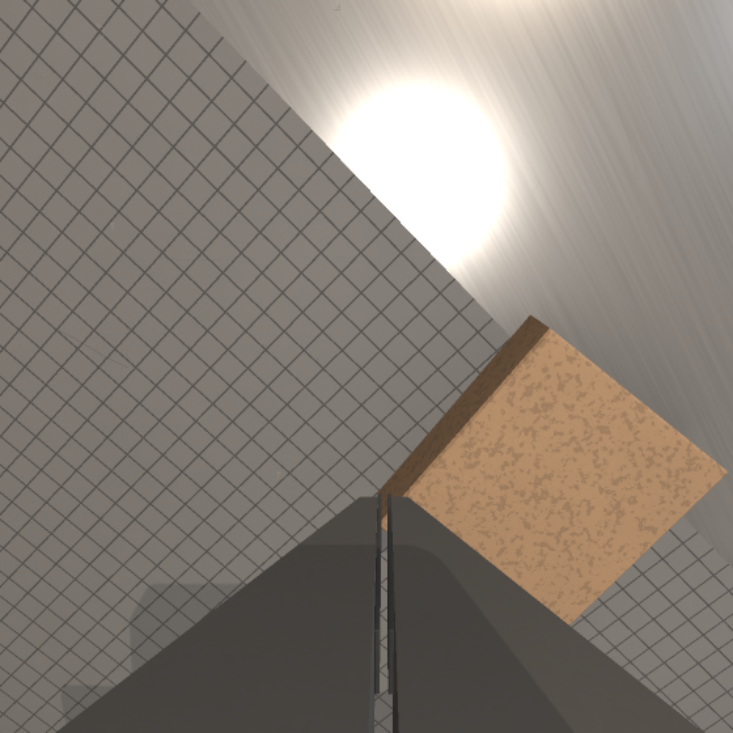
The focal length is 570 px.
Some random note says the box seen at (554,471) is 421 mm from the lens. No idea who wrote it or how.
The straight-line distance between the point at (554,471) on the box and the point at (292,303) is 98 mm.
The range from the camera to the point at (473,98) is 172 mm.
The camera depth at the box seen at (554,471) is 175 mm.
